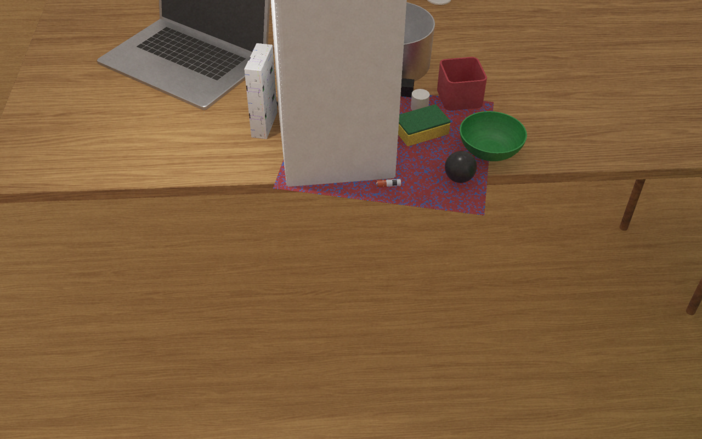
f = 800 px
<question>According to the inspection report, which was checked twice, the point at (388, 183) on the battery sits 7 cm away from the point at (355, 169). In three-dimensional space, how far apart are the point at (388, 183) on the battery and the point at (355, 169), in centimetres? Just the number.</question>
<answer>7</answer>
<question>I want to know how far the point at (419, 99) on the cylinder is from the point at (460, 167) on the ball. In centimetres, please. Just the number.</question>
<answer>25</answer>
